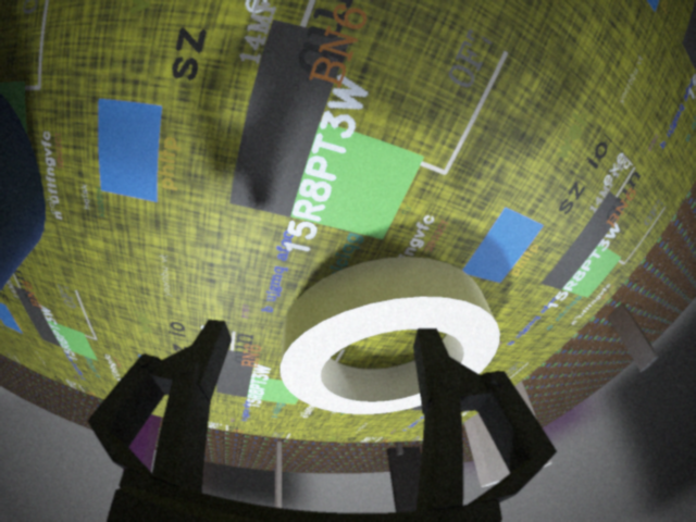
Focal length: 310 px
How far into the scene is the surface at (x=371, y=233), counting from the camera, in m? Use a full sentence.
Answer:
Seen from the camera, the surface at (x=371, y=233) lies at a depth of 0.122 m.
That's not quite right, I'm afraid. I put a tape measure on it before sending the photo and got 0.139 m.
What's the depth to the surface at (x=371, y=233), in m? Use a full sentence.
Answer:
The camera is separated from the surface at (x=371, y=233) by 0.139 m.
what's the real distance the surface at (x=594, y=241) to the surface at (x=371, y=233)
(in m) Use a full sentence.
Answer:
In the real scene, the surface at (x=594, y=241) and the surface at (x=371, y=233) are separated by 0.151 m, point to point.
